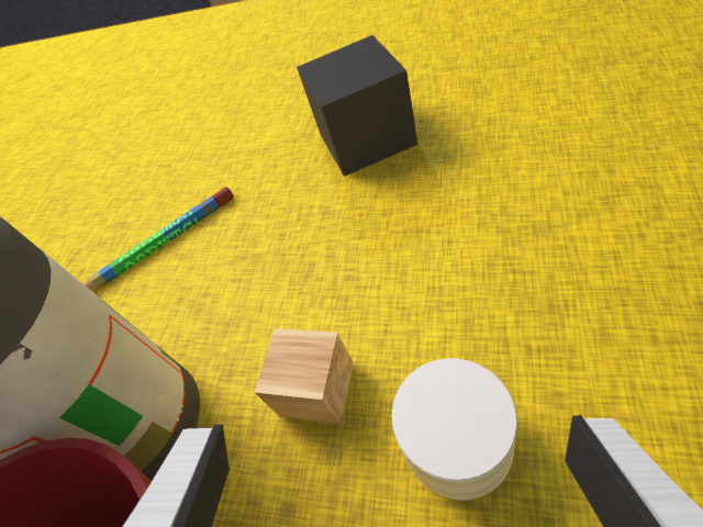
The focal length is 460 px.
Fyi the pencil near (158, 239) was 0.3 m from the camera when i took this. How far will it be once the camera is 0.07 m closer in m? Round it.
0.23
